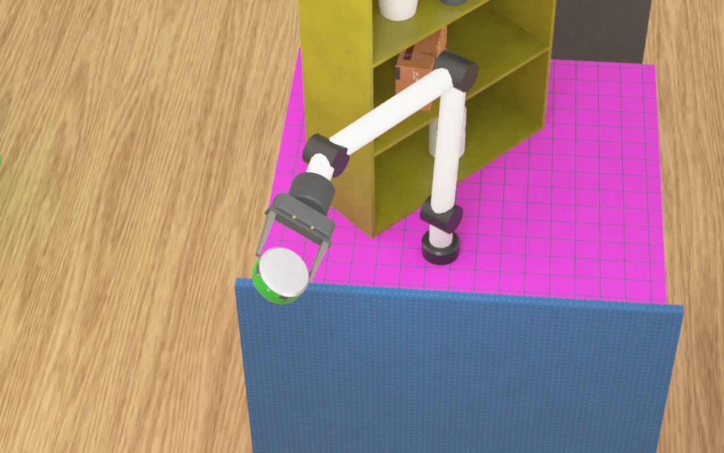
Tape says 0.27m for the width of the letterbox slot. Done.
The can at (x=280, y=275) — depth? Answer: 2.43m
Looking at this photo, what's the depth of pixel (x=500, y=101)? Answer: 3.23m
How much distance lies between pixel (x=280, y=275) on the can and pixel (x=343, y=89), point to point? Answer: 0.48m
